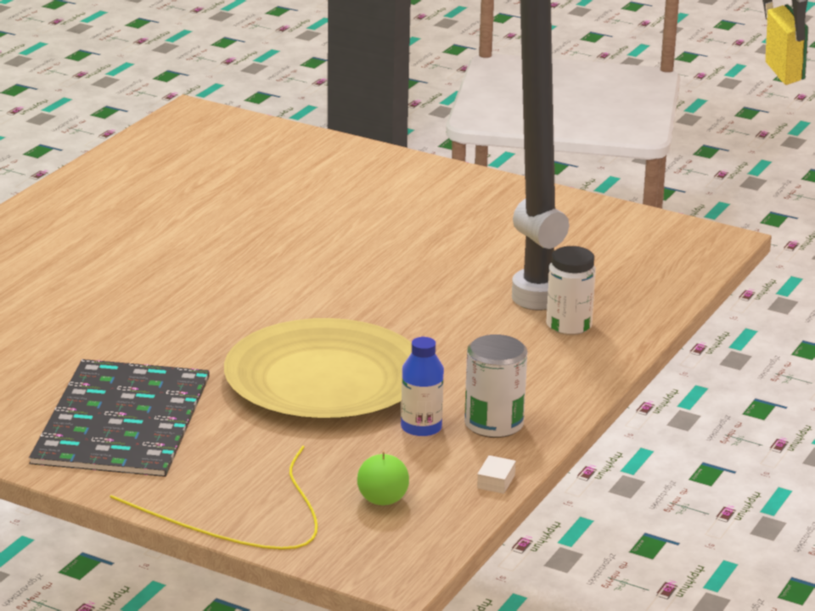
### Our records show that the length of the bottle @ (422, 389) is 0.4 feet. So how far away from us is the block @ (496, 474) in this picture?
The camera is 8.8 feet from the block @ (496, 474).

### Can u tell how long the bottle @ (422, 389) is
0.4 feet end to end.

